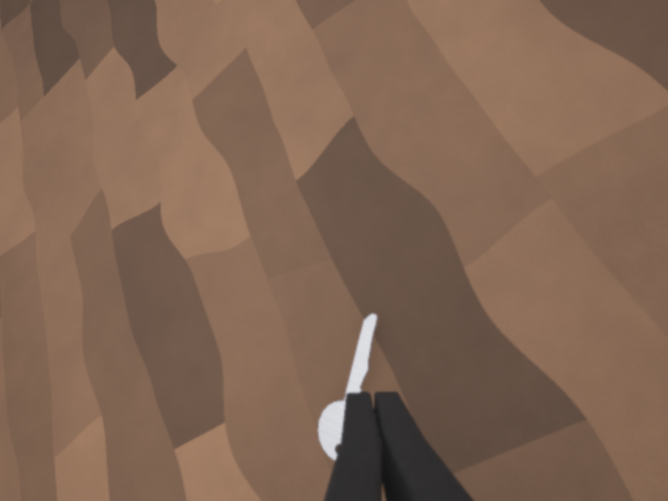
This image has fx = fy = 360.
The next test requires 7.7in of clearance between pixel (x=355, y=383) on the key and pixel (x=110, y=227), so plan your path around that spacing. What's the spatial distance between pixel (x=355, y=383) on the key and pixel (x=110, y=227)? 6.8in
